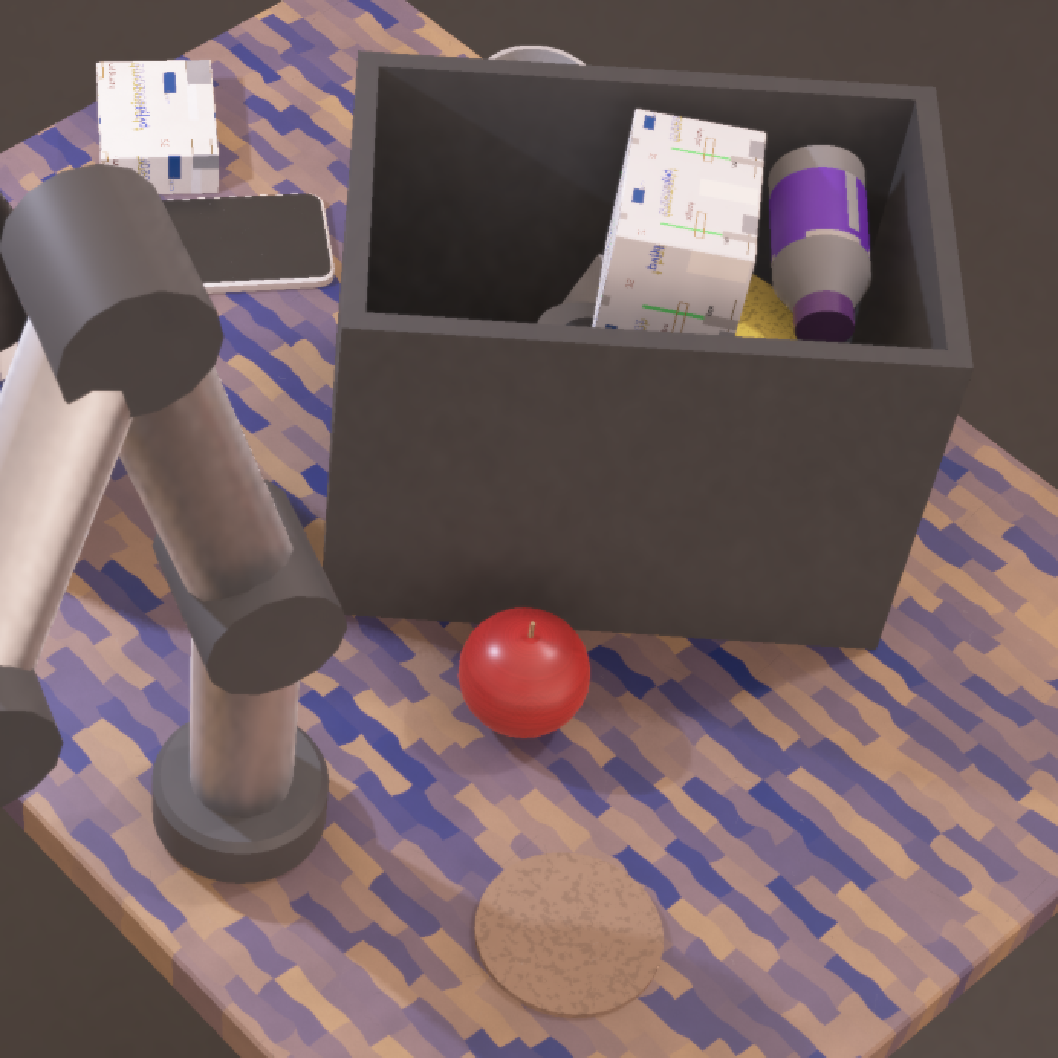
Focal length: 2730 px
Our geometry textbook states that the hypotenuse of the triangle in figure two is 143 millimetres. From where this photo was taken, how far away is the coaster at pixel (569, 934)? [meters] 1.35 m
